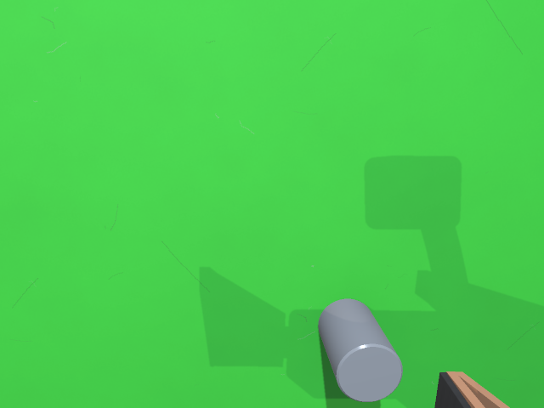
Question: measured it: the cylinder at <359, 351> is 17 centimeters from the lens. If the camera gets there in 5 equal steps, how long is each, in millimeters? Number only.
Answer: 34

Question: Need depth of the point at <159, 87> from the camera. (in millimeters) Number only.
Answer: 176

